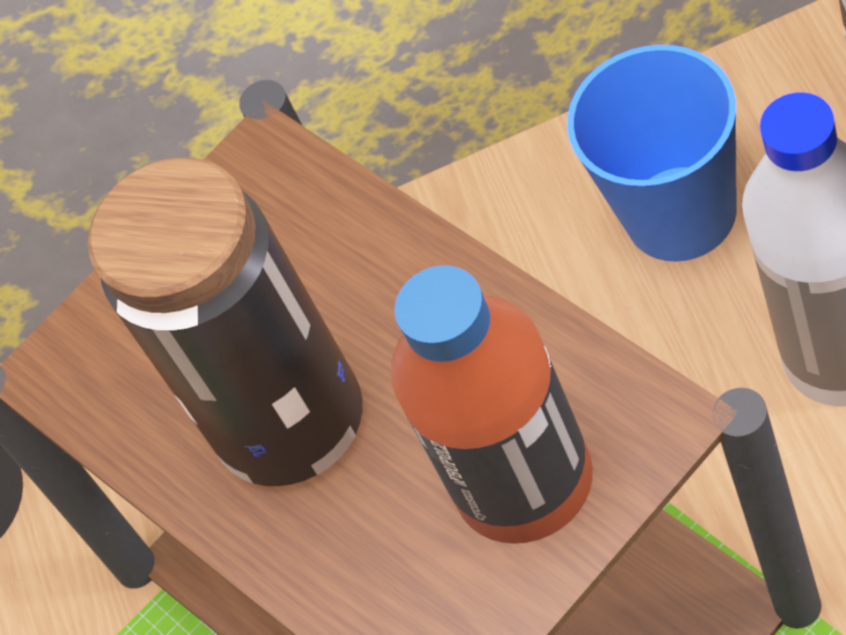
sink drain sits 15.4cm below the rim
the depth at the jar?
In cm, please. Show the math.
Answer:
Real size ~ 6.0 cm
Opposite edges: (156, 369), (297, 275)
Size in the image = sqrt((297 - 156)**2 + (369 - 275)**2) = 169 px
Focal length ~ 2410 px
Distance = focal length * real size / size in the image = 2410 * 6.0 / 169 = 85.6 cm
